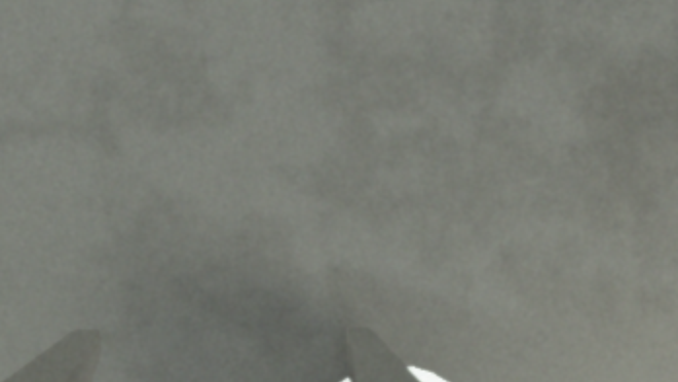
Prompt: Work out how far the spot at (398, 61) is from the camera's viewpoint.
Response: 6.4 inches

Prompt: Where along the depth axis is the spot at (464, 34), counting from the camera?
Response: 6.6 inches

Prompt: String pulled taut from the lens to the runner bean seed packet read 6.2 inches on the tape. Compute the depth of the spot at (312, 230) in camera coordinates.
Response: 6.2 inches

